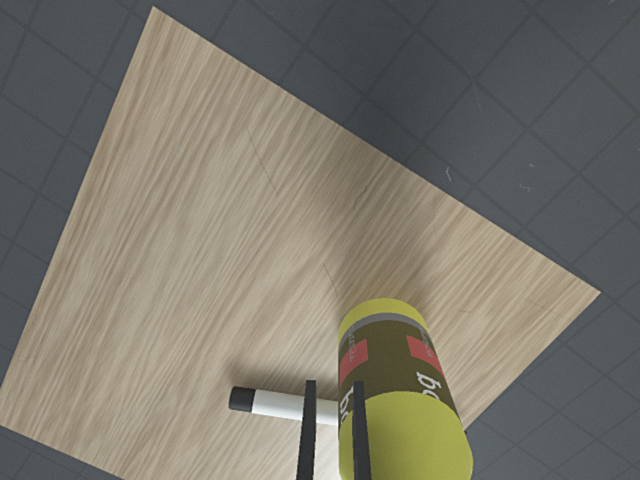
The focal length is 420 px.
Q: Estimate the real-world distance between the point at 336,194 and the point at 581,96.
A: about 0.118 m
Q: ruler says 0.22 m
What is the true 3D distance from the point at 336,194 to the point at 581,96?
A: 0.22 m
